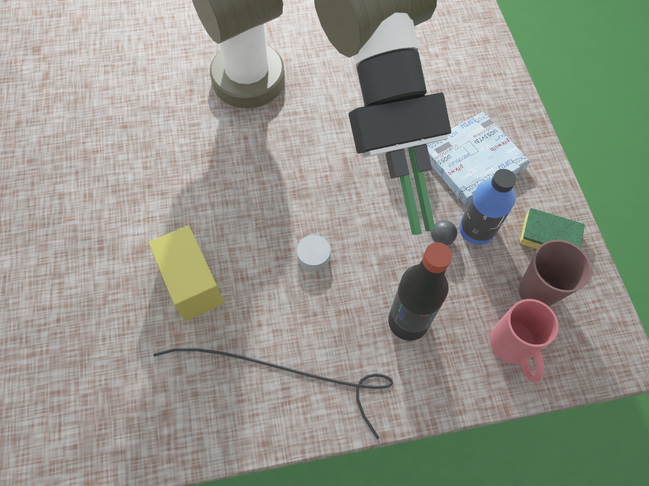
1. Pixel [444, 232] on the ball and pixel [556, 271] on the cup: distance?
Approximately 170 mm.
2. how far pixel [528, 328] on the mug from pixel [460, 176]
Approximately 261 mm.
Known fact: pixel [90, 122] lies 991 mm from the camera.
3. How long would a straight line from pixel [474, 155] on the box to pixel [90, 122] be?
Approximately 653 mm.
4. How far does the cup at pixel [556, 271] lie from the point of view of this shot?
Approximately 841 mm.
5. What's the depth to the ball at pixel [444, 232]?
Approximately 862 mm.
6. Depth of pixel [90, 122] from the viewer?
991 mm.
